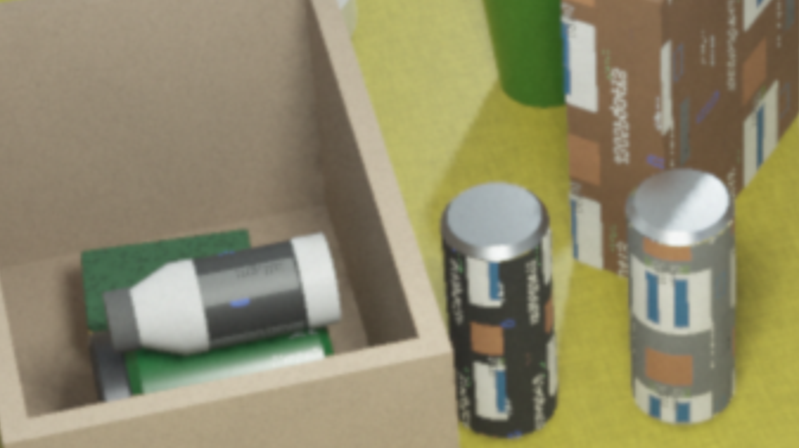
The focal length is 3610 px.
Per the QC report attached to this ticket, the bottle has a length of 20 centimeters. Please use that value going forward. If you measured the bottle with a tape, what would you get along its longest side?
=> 20 centimeters.
